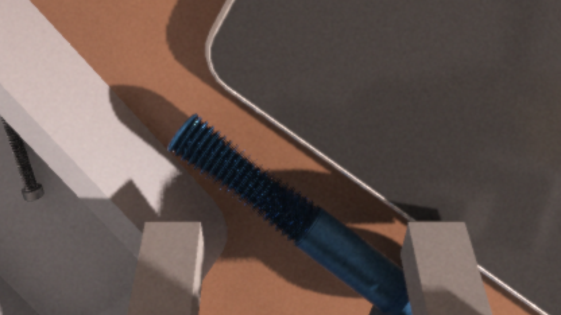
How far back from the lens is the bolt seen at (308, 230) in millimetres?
140 millimetres.
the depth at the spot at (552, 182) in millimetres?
125 millimetres.
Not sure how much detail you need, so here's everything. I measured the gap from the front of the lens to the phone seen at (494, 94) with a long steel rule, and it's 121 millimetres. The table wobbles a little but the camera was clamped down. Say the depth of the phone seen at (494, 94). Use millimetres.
121 millimetres.
